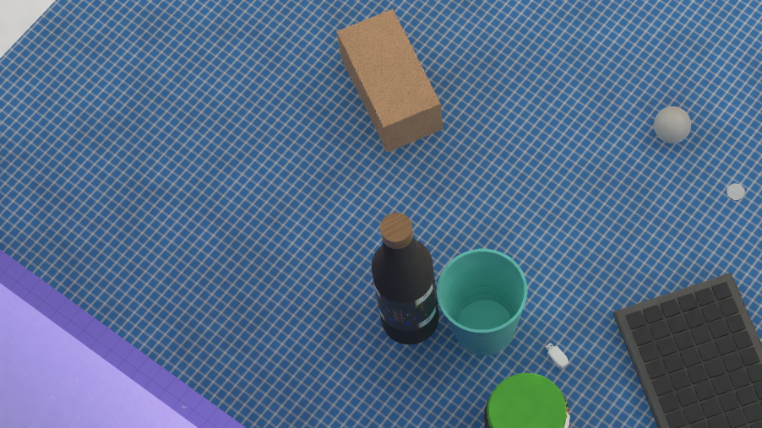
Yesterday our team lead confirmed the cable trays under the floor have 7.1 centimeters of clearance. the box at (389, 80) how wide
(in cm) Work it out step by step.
Depth ≈ 221.7 cm
Edge pixels: (359, 95), (421, 65)
Apparent size = sqrt((421 - 359)^2 + (95 - 65)^2) = 69 px
Focal length ≈ 2090 px
Physical size = depth * apparent size / focal length = 221.7 * 69 / 2090 = 7.3 cm
